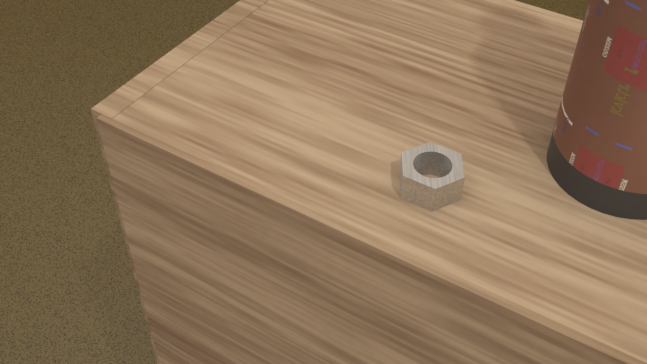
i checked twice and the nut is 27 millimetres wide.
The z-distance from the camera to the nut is 334 millimetres.
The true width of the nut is 27 millimetres.
